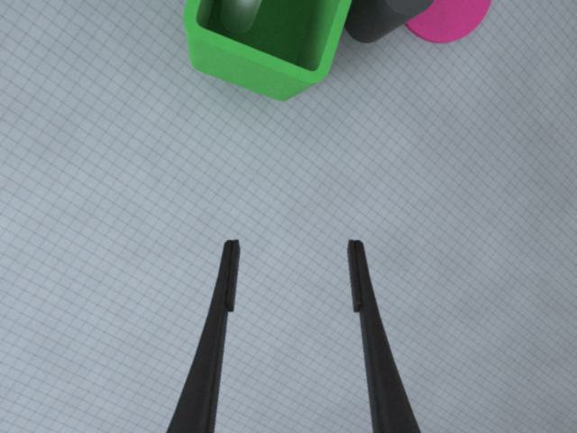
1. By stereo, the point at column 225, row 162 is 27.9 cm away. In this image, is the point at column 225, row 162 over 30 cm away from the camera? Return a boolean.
false
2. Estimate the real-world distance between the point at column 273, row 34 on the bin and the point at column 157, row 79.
8.6 cm
